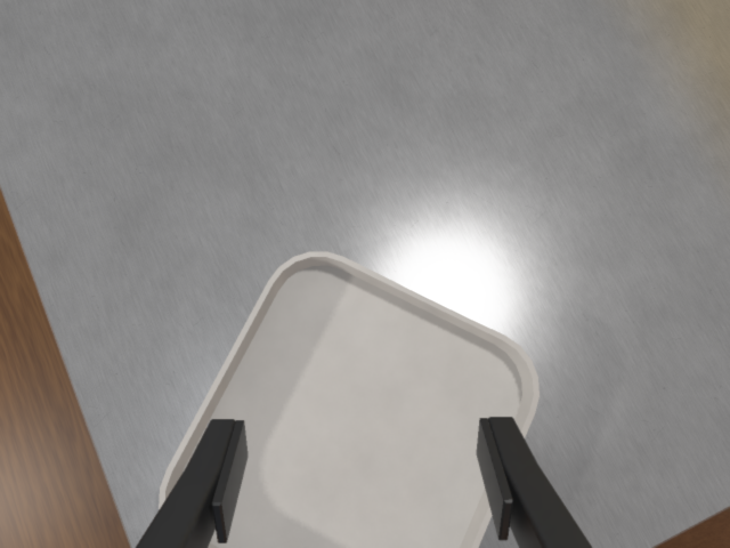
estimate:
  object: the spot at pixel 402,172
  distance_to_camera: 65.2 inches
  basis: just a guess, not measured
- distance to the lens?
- 19.6 inches
